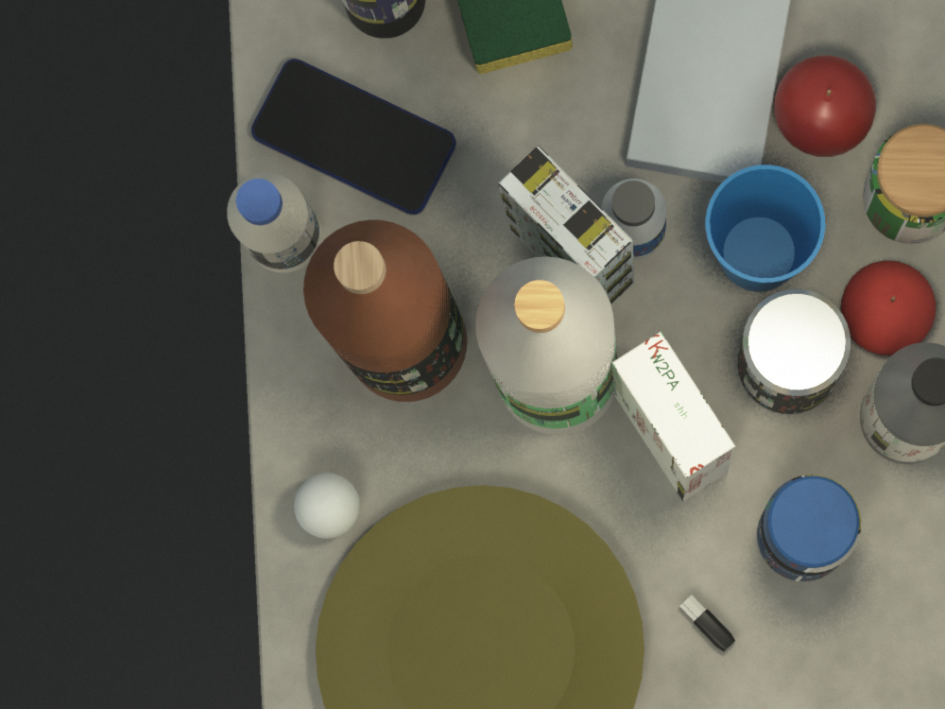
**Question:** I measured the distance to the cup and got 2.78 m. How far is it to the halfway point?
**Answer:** 1.39 m

